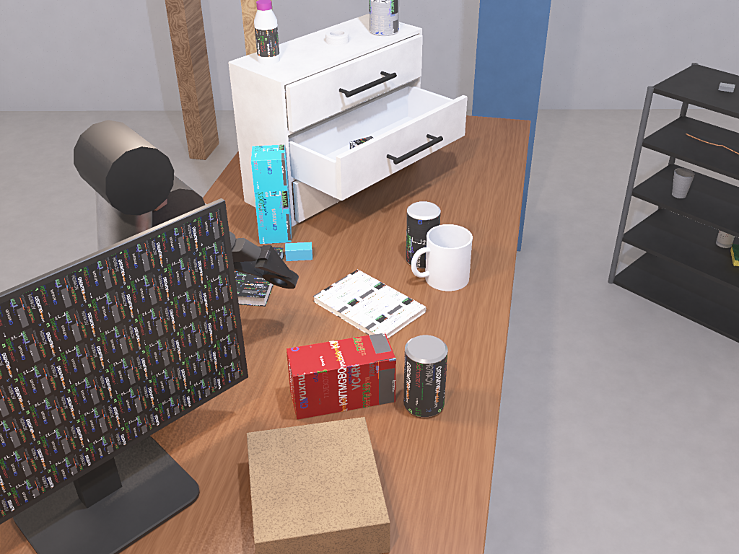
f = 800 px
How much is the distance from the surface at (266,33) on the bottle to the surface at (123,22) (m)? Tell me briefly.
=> About 2.951 m, straight-line.
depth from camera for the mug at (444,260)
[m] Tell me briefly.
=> Roughly 1.501 m from the viewpoint.
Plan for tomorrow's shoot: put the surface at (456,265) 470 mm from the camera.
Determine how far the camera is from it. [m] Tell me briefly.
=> Close to 1.507 m.
